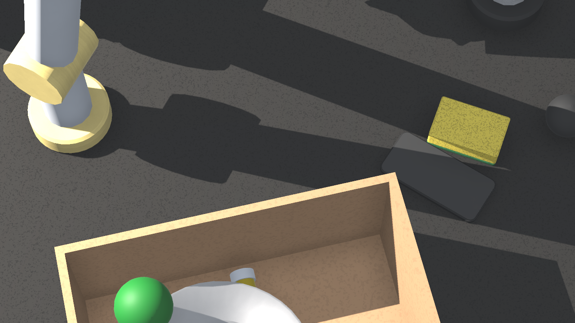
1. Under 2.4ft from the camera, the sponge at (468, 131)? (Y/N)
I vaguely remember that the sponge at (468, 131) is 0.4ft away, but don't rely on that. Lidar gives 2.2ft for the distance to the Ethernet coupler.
N
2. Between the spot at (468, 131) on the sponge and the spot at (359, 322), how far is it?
1ft
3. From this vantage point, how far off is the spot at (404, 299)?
5.2ft
